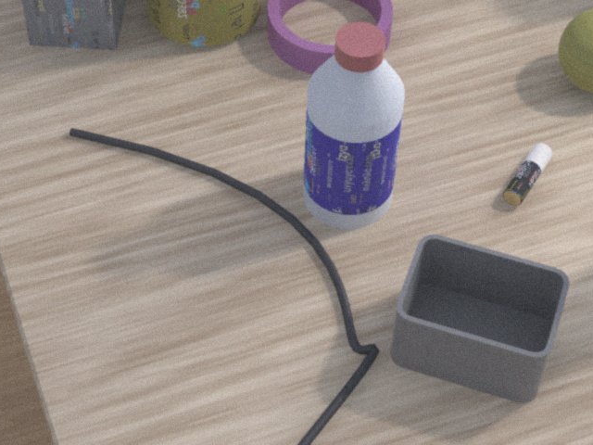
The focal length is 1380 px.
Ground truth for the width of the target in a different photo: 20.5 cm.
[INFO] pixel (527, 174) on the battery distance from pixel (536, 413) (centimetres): 17.8
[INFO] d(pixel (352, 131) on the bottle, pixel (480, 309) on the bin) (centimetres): 14.3
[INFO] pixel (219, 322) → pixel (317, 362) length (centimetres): 6.9
